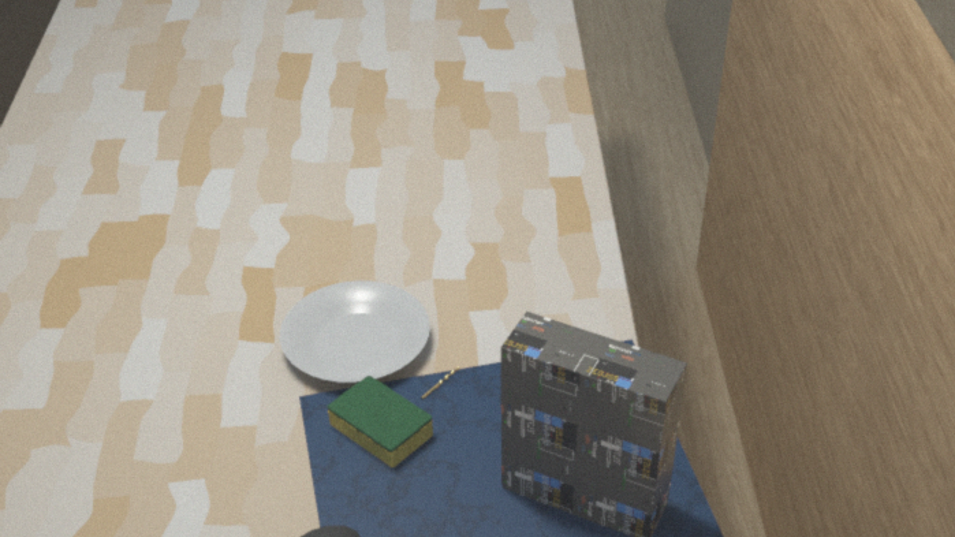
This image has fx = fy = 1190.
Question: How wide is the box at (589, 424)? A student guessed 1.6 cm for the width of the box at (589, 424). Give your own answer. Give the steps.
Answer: Depth ~ 120.1 cm
Opposite edges: (501, 398), (674, 454)
Span in pixels = sqrt((674 - 501)**2 + (454 - 398)**2) = 182 px
Real span = depth * span in pixels / focal length = 120.1 * 182 / 1190 = 18.4 cm
